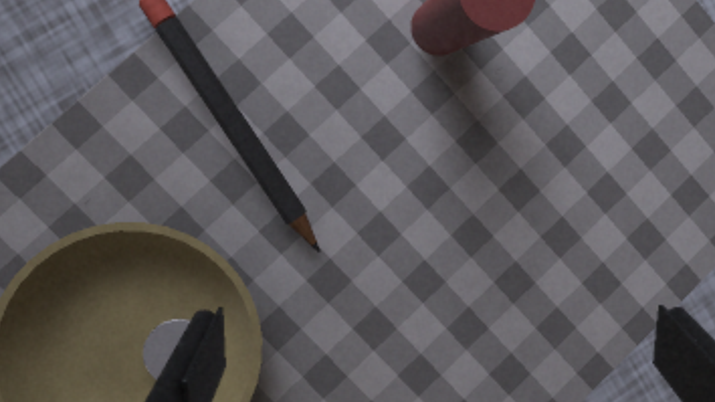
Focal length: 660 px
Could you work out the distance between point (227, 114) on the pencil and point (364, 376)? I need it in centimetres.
11.7
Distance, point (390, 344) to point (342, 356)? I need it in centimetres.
2
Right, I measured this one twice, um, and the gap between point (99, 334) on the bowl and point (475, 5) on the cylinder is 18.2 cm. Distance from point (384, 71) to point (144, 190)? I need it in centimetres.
10.2
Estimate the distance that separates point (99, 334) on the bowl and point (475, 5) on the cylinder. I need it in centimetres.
18.2
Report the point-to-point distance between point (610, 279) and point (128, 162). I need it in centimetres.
20
